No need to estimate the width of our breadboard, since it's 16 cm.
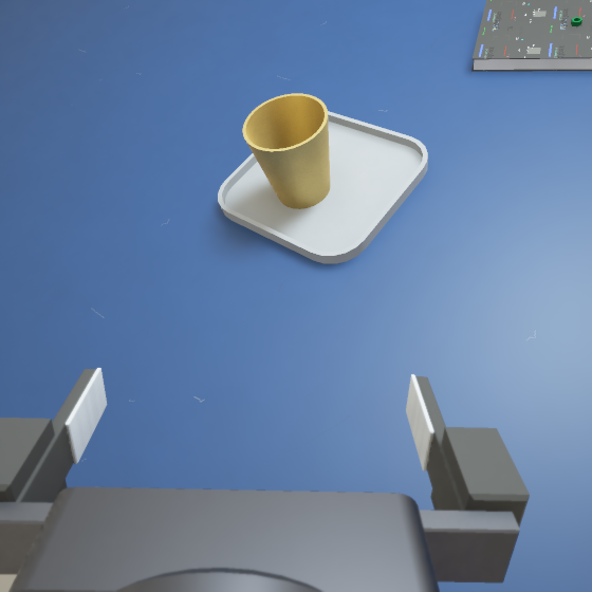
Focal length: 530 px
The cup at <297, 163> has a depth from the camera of 47.3 cm.
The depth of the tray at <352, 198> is 52.6 cm.
